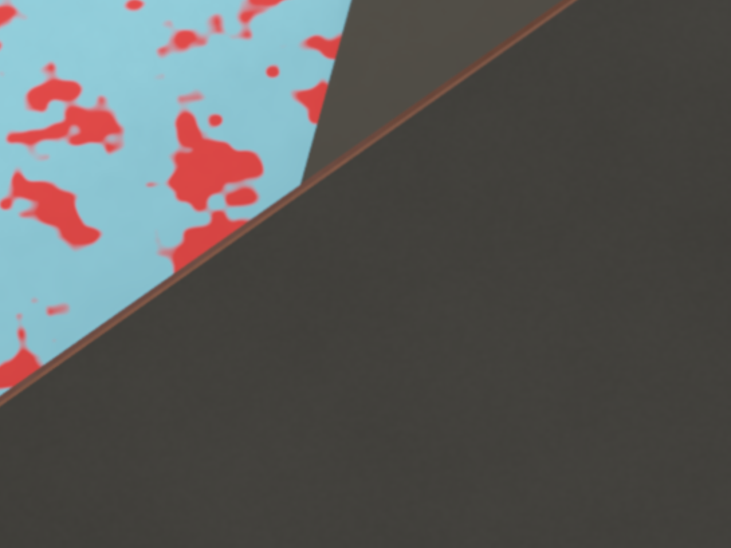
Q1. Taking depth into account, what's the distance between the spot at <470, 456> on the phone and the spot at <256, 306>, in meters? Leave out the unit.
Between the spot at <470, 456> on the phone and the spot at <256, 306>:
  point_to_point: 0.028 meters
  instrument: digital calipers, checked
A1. 0.028

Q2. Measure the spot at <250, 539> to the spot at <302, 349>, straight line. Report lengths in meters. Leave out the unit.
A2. 0.022

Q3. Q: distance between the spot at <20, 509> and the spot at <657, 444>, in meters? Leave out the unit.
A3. 0.063

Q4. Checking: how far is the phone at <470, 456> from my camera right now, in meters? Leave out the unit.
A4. 0.283

